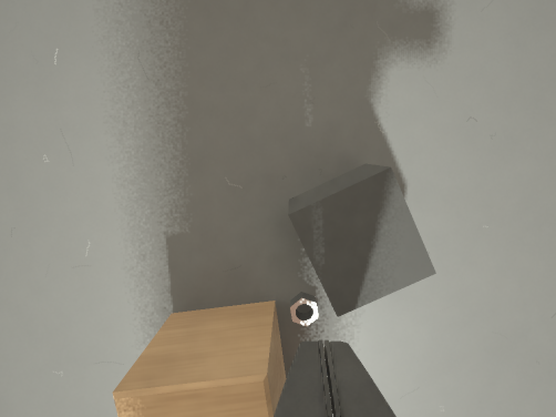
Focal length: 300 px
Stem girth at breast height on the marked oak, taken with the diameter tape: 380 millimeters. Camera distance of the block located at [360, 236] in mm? 106
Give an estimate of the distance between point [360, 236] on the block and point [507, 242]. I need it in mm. 90
